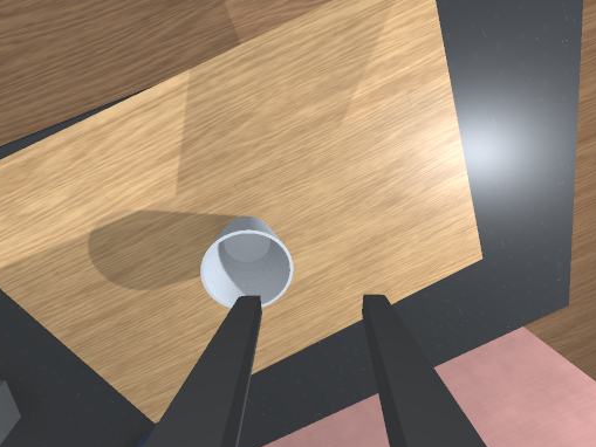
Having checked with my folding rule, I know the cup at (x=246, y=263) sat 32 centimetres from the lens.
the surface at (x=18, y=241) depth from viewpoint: 28.1 centimetres
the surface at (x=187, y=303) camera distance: 33.2 centimetres
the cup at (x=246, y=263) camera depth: 32 centimetres
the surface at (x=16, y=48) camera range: 78.3 centimetres
